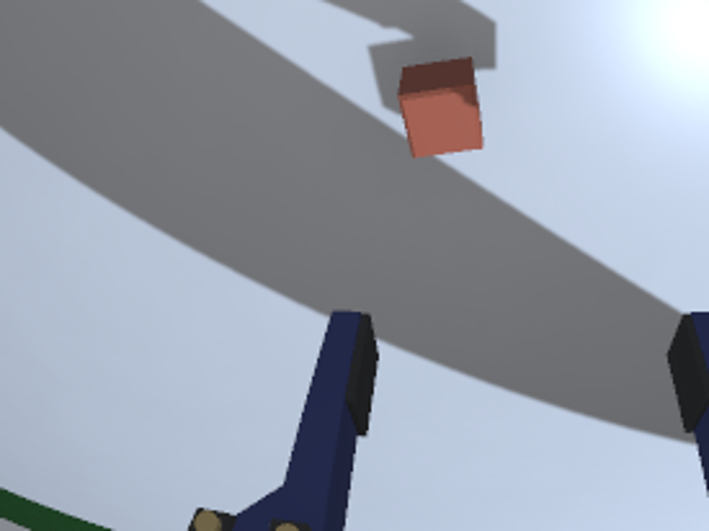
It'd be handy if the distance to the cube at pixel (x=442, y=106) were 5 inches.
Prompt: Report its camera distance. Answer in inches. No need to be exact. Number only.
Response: 6

